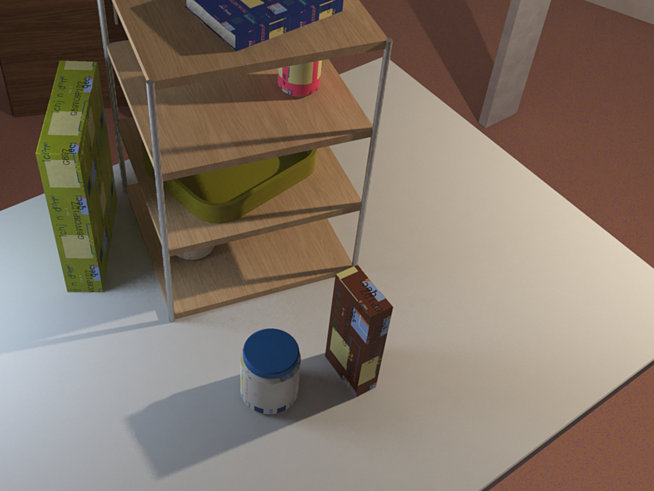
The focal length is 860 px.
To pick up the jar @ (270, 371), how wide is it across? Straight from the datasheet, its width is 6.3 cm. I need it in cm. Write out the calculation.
Actual span ≈ 6.3 cm, as given
There's nothing to calculate: the width is 6.3 cm.
